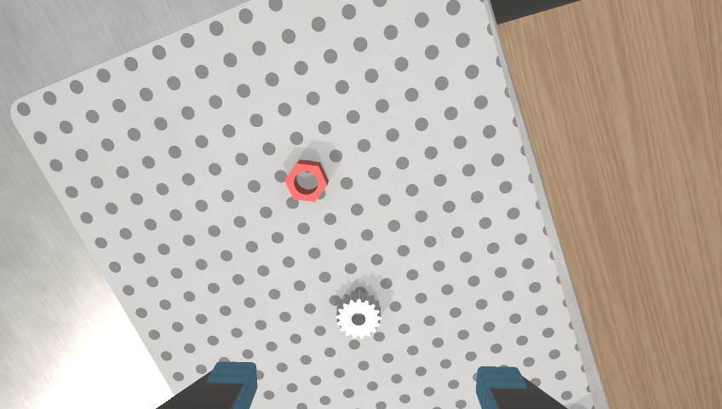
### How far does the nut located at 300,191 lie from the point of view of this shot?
roughly 32.1 cm

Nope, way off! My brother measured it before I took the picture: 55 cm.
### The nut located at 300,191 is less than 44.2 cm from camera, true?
no

